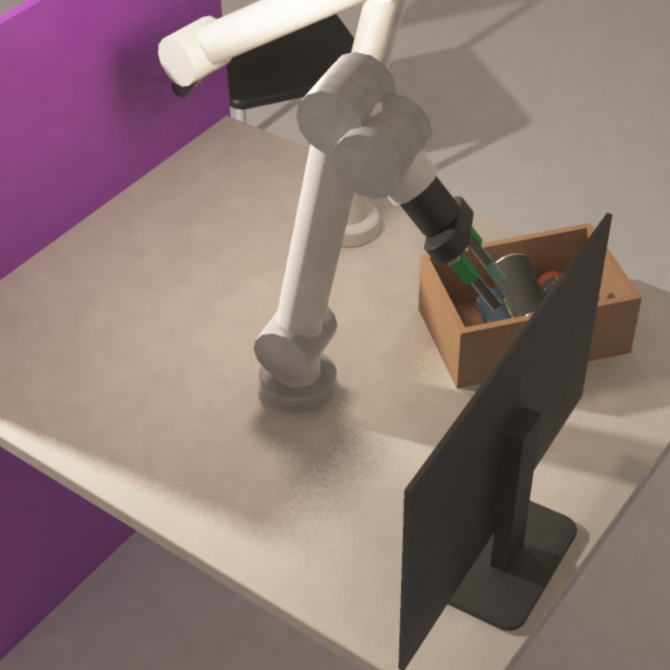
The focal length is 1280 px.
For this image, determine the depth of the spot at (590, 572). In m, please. ~2.9 meters
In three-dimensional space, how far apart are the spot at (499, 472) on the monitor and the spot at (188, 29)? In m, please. ~0.93 meters
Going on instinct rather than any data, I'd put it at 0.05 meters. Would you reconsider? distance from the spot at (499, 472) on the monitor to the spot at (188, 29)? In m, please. ~0.93 meters
